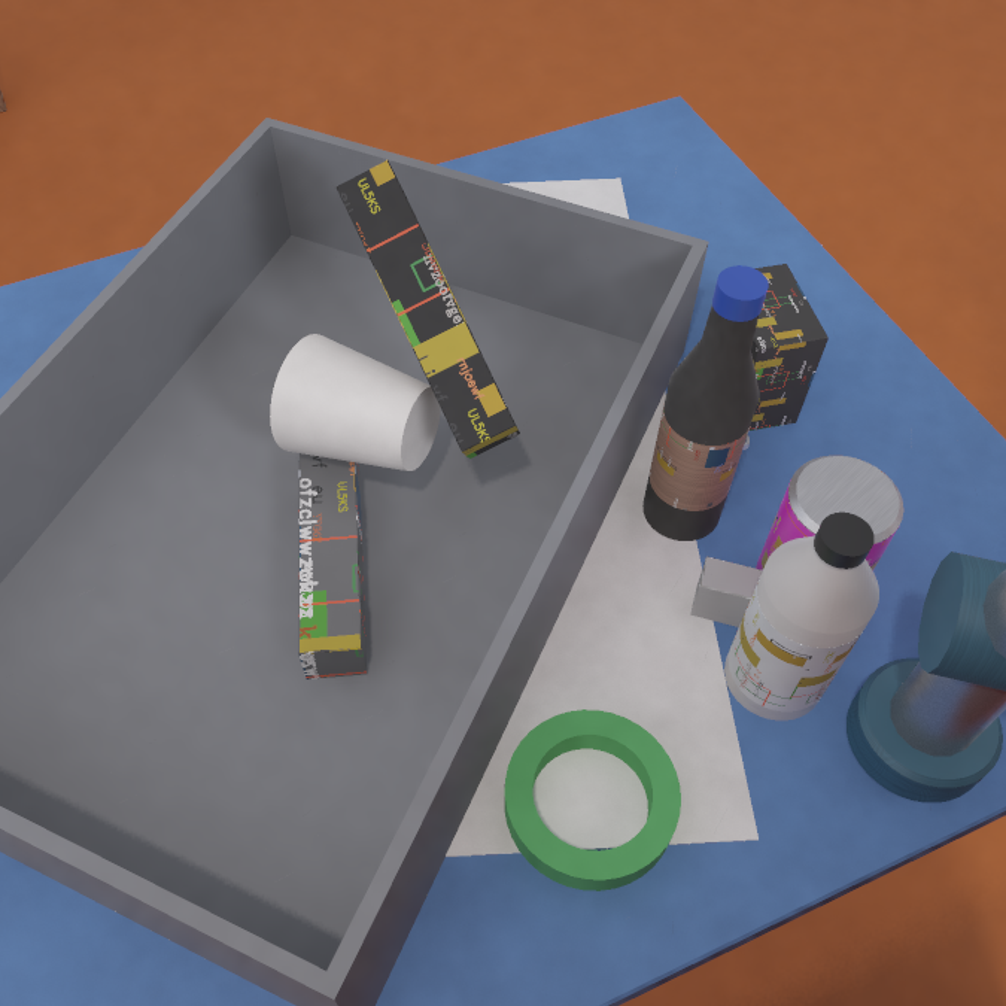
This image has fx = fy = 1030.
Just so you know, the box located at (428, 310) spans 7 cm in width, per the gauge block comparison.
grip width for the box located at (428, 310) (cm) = 7
